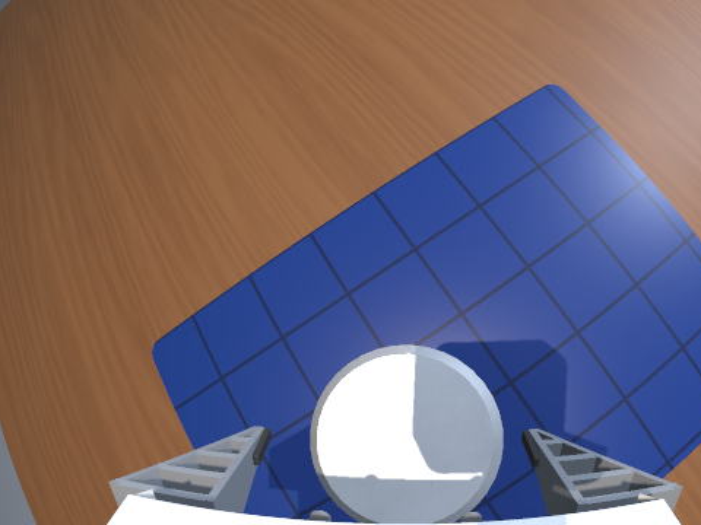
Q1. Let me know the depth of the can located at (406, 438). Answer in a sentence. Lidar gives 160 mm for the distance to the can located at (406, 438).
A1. The camera is separated from the can located at (406, 438) by 160 mm.

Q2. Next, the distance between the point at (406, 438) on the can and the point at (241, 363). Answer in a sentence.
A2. As the crow flies, the point at (406, 438) on the can to the point at (241, 363) is 169 mm.

